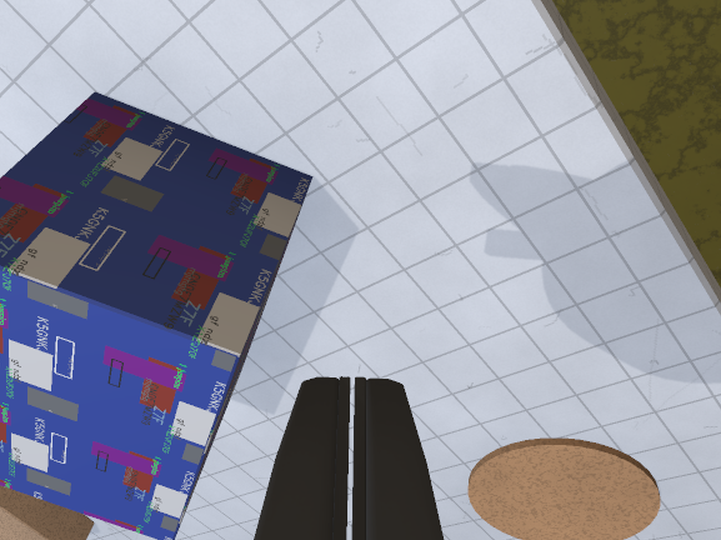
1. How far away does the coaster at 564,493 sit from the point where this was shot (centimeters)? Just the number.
34
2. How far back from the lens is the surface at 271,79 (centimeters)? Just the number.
22
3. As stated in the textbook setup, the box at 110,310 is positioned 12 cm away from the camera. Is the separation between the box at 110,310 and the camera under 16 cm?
yes
